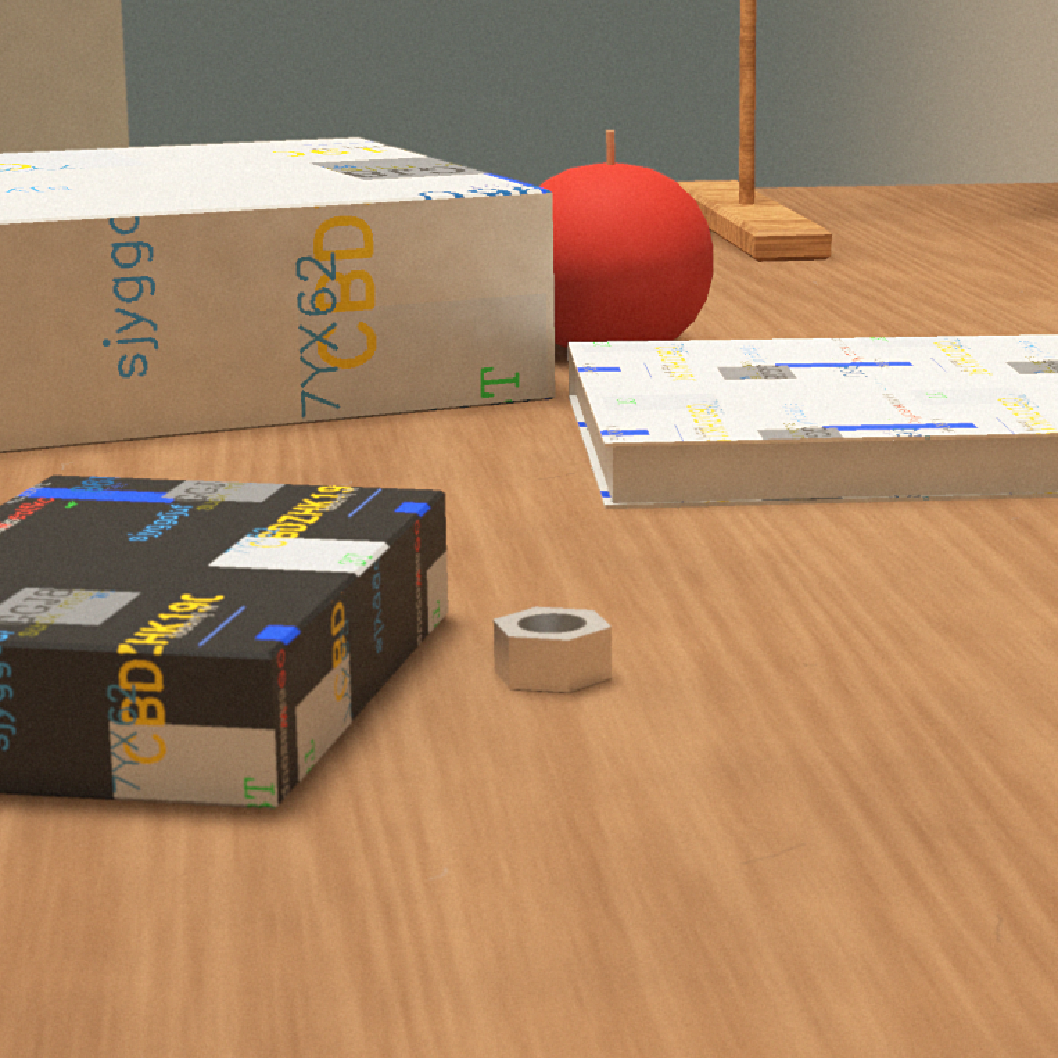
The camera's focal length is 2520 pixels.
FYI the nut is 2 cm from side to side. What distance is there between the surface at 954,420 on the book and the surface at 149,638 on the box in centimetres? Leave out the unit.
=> 24.6
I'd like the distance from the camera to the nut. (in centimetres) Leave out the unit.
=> 43
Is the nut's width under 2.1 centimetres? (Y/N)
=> Y
